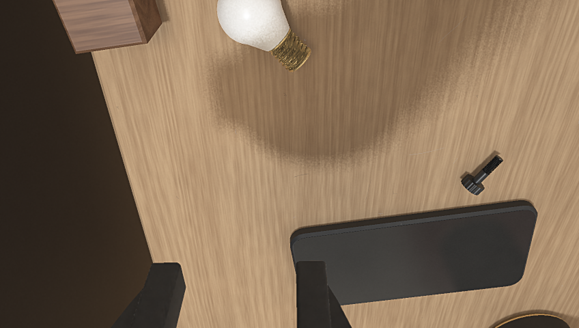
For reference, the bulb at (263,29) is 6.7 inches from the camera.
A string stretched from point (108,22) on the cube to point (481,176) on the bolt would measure 7.8 inches.
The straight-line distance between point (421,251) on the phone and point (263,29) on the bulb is 6.8 inches.
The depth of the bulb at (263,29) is 6.7 inches.
